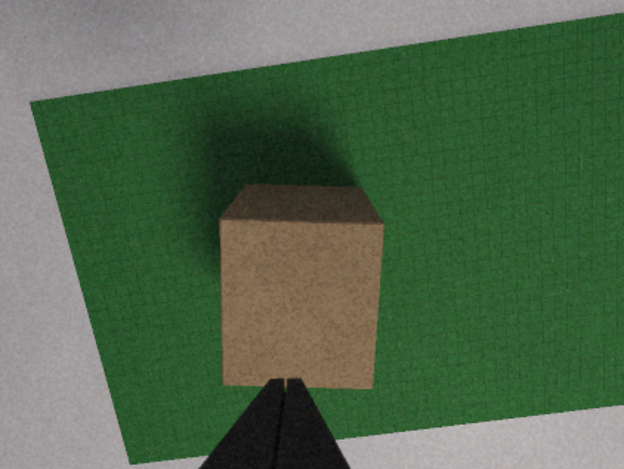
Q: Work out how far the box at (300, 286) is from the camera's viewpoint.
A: 21.5 cm.
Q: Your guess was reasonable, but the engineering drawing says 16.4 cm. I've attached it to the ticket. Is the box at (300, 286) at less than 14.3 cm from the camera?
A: Nope.
